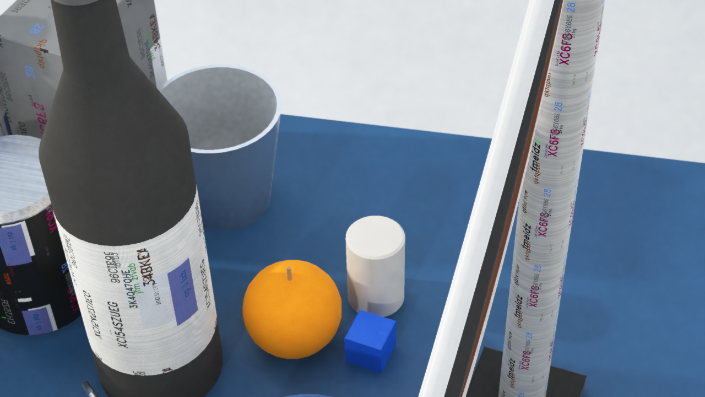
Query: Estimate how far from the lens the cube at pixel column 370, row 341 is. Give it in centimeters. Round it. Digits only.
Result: 75
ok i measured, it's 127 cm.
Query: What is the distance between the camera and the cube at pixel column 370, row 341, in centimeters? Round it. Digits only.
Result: 127
